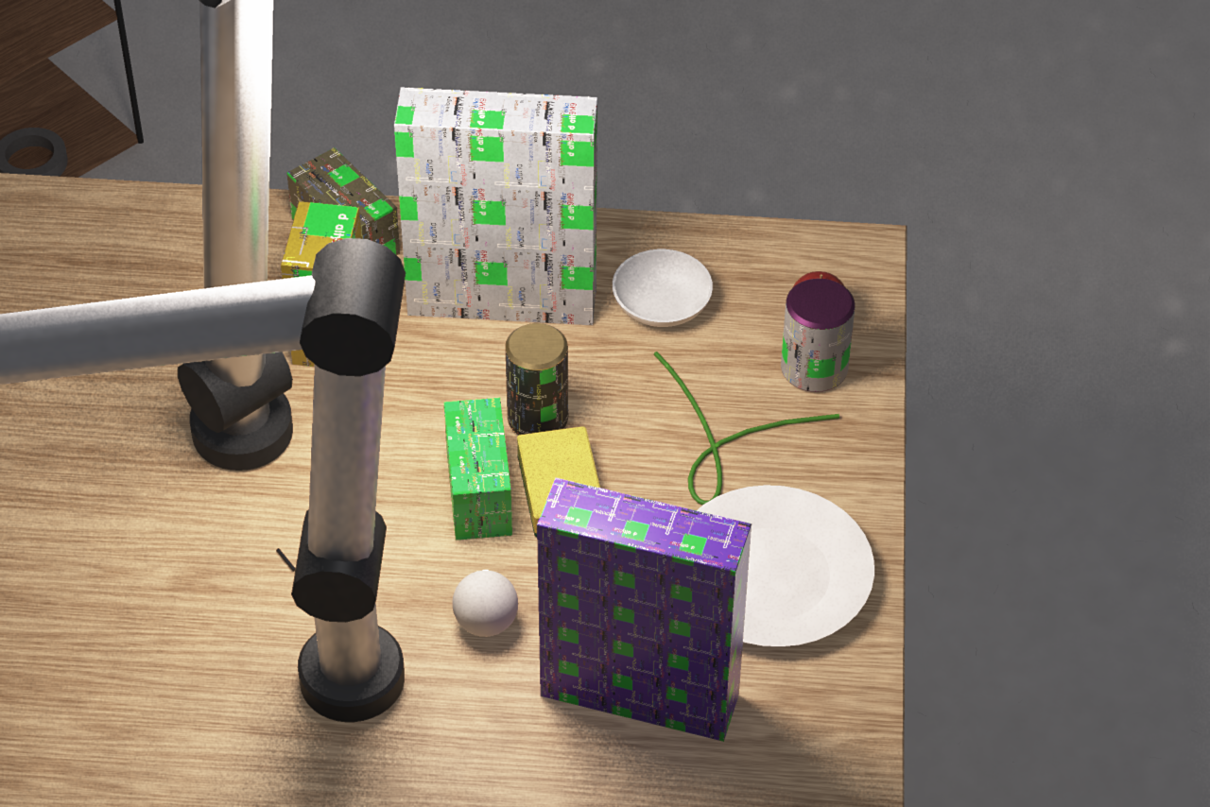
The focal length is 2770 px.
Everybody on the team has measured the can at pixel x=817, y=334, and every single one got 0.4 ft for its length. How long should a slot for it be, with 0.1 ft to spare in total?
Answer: 0.5 ft.
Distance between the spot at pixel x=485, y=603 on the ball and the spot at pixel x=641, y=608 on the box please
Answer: 0.7 ft.
